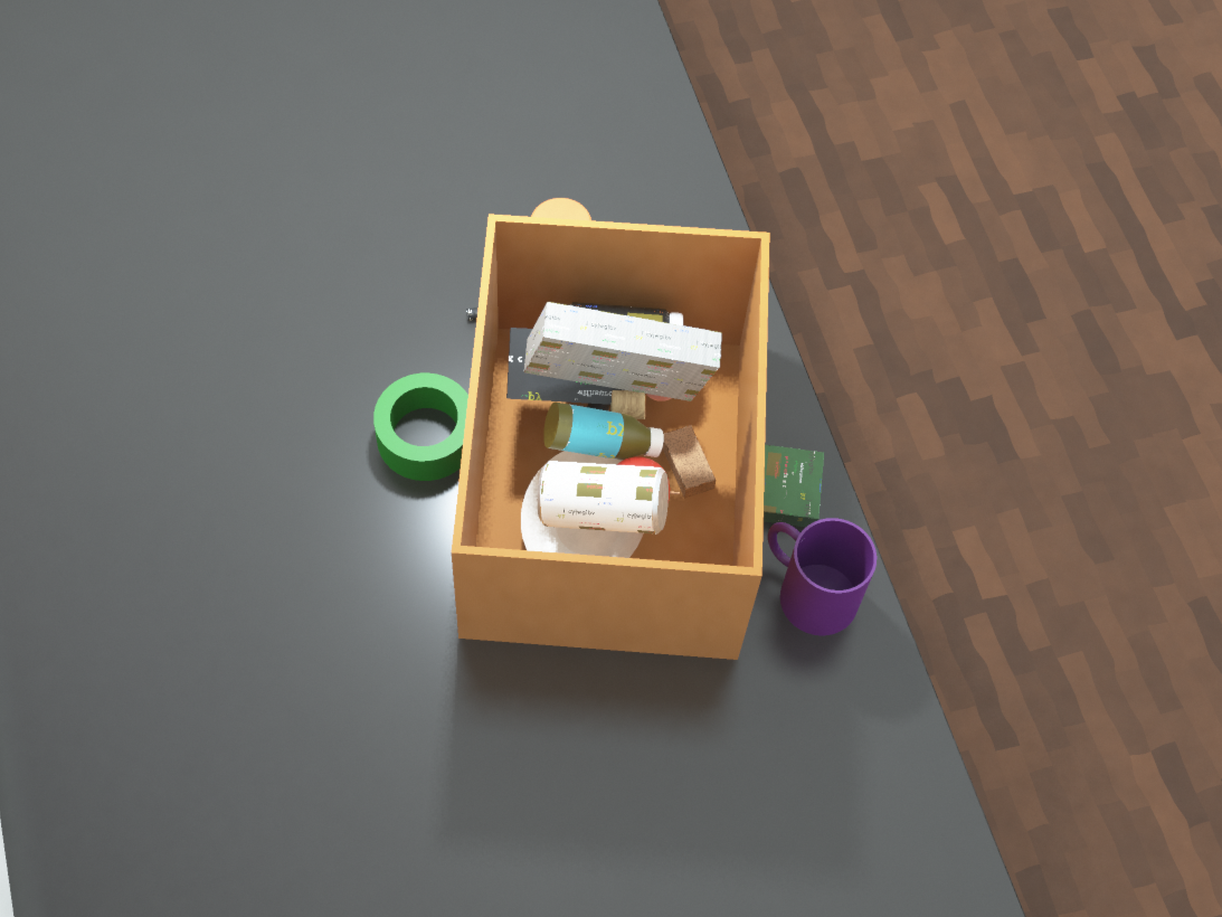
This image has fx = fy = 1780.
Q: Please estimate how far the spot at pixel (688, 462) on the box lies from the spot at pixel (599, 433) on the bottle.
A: around 0.2 meters
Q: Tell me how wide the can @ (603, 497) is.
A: around 0.06 meters
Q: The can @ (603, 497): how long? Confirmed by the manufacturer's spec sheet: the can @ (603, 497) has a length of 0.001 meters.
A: I think there's been a mix-up: it looks like 0.13 meters, not 0.001 meters.
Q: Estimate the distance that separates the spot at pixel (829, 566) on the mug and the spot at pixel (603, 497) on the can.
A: around 0.33 meters
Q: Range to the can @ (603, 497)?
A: around 1.75 meters
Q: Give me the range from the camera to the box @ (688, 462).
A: around 1.99 meters
